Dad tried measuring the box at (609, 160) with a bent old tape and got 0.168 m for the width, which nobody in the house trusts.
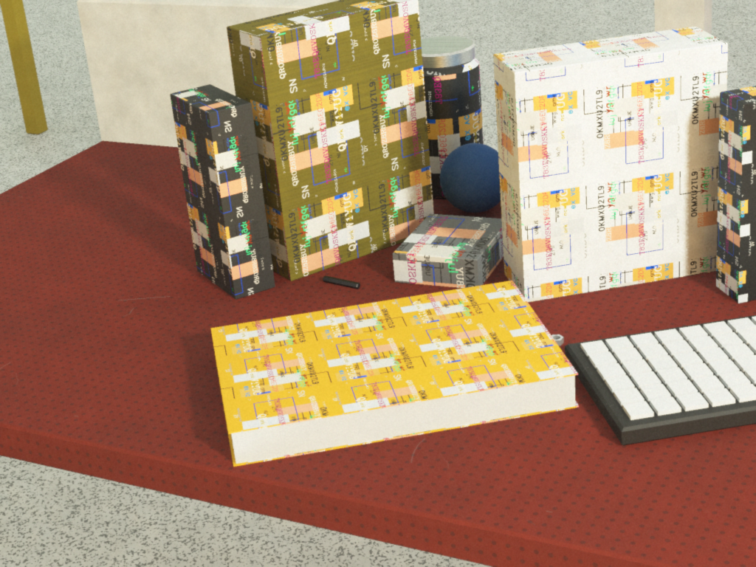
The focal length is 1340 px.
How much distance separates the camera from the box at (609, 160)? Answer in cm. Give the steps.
True size ≈ 17.6 cm
Edge pixels: (499, 170), (718, 158)
Size in pixels = √((718 − 499)² + (170 − 158)²) = 219 px
Depth = focal length × true size ÷ size in pixels = 1340 × 17.6 ÷ 219 = 107.7 cm
